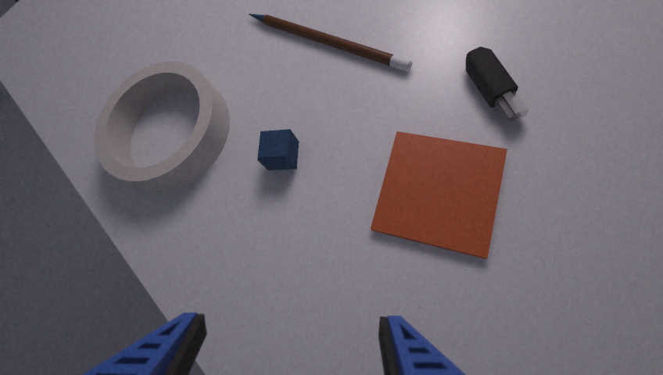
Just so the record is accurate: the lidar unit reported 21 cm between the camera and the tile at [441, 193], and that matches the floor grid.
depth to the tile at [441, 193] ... 21 cm
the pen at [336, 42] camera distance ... 26 cm
